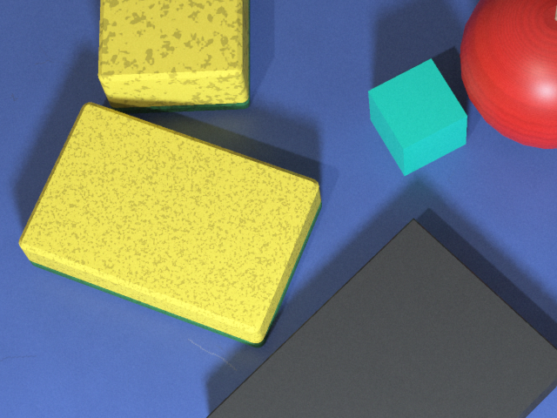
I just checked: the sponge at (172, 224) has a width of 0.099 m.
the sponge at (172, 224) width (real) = 0.099 m
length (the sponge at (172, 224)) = 0.149 m
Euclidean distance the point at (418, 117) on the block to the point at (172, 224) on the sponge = 0.149 m
